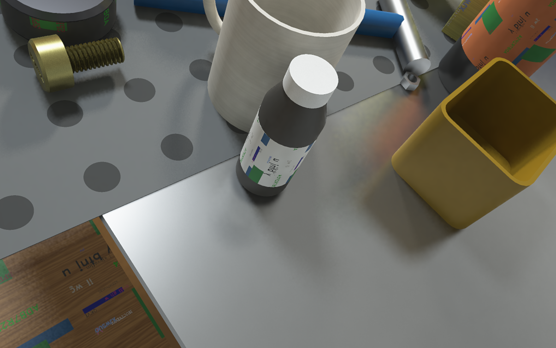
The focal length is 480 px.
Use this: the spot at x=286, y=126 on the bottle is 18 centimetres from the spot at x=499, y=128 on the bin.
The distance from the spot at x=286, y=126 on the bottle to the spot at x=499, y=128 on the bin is 18 centimetres.
